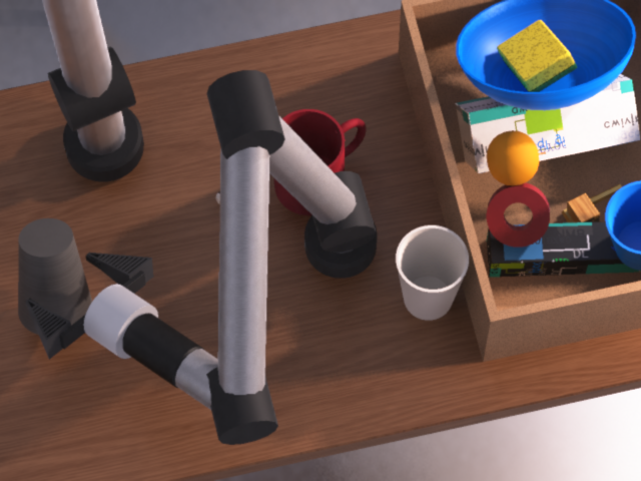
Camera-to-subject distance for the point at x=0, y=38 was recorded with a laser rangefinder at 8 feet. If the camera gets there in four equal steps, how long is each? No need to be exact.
2 feet

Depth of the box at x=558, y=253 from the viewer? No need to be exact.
roughly 6 feet

